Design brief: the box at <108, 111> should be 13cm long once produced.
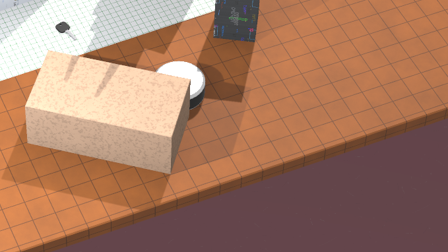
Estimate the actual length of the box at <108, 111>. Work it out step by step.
Distance: about 248.9 cm
Opposite edges: (30, 94), (185, 127)
Size in pixels = sqrt((185 - 30)^2 + (127 - 94)^2) = 158 px
Focal length: about 1590 px
Actual size = distance * size in pixels / focal length = 248.9 * 158 / 1590 = 24.7 cm
